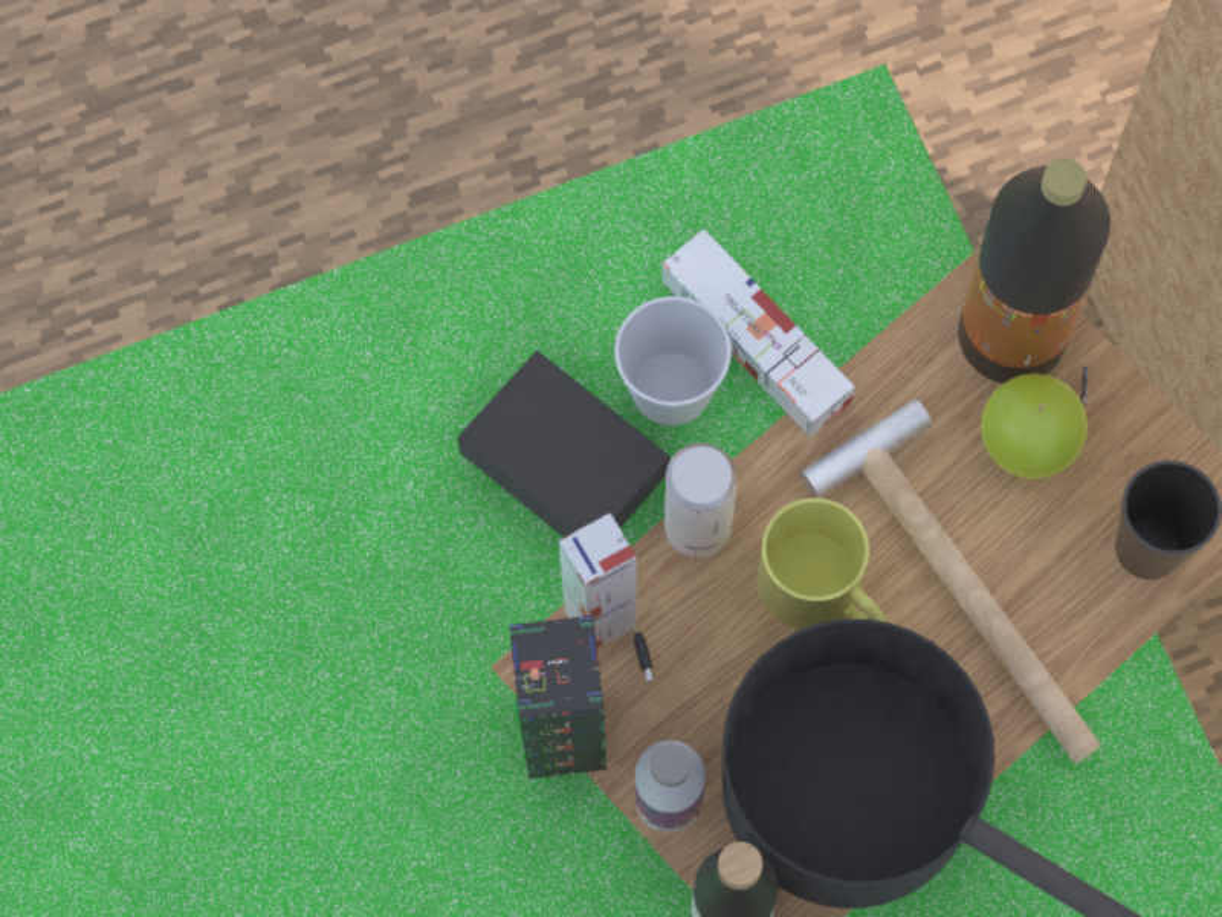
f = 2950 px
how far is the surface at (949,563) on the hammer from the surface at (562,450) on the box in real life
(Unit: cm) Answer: roughly 31 cm
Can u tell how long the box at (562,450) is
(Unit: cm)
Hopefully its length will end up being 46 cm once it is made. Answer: roughly 14 cm
